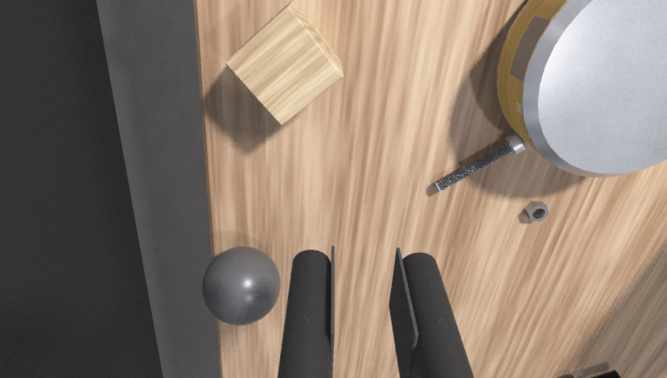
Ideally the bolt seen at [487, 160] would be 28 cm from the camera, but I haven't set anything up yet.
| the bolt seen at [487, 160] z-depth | 20 cm |
